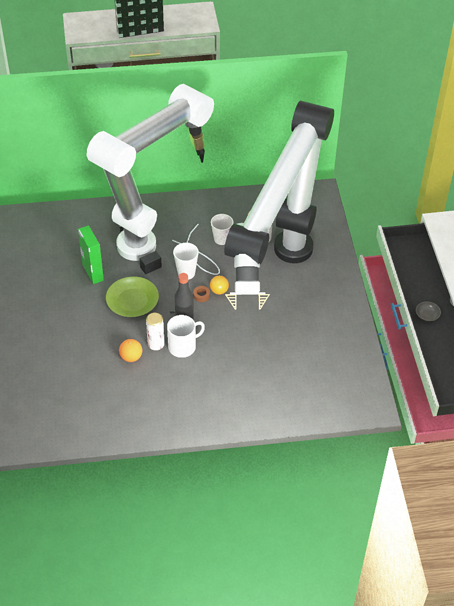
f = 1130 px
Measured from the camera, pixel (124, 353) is 3.54 meters away.
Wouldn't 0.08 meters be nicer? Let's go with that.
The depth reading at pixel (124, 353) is 3.54 meters.
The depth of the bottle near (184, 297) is 3.55 meters.
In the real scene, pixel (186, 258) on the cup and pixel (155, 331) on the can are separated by 0.38 meters, point to point.
